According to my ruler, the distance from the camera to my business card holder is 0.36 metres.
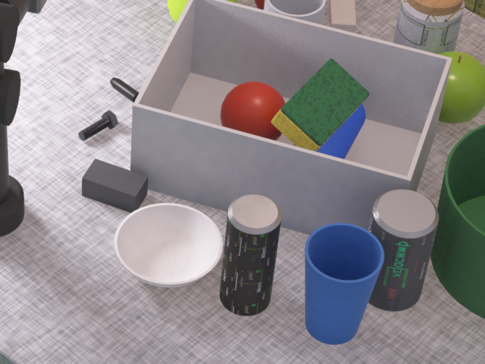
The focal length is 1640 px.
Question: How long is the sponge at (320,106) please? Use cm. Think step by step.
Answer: Depth ≈ 175.6 cm
Edge pixels: (288, 139), (350, 75)
Apparent span = √((350 - 288)² + (139 - 75)²) = 89 px
Real span = depth · apparent span / focal length = 175.6 · 89 / 1640 = 9.5 cm
